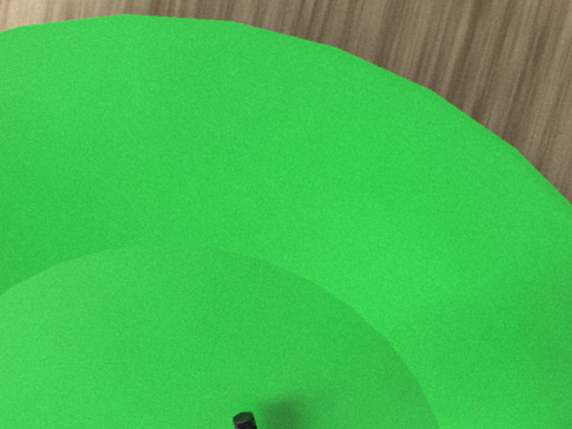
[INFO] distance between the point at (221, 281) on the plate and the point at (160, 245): 0.7 in
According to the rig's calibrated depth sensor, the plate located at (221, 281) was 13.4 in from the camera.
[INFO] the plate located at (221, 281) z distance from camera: 13.4 in
